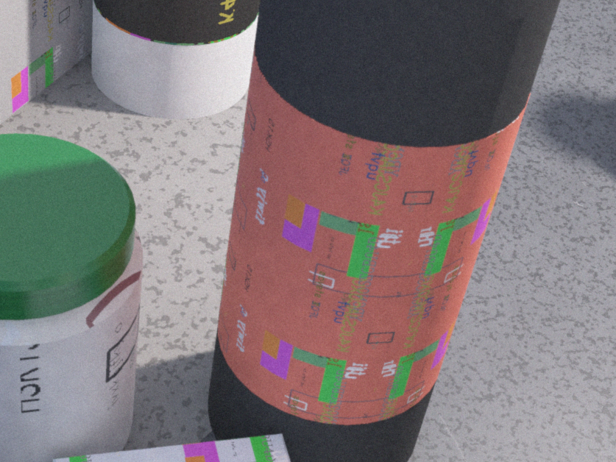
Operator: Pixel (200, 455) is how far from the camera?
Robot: Seen from the camera, pixel (200, 455) lies at a depth of 36.7 centimetres.
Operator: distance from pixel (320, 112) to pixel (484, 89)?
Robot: A string stretched from pixel (320, 112) to pixel (484, 89) would measure 4.1 centimetres.
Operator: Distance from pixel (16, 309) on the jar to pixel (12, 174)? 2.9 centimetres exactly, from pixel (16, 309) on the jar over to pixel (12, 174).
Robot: Taking depth into account, pixel (16, 309) on the jar and pixel (12, 174) are 2.9 centimetres apart.
